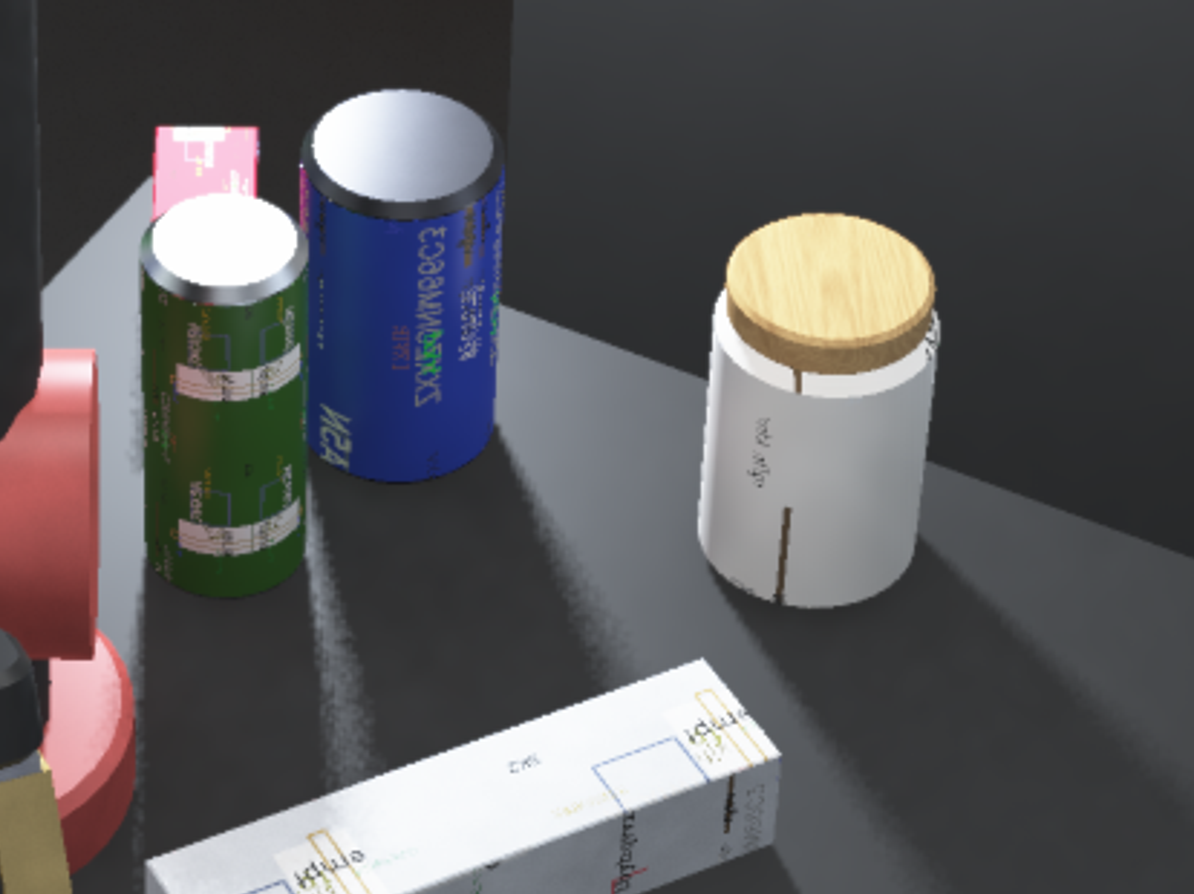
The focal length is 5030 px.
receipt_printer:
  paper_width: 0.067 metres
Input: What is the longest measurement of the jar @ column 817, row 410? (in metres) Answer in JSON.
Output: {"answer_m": 0.13}
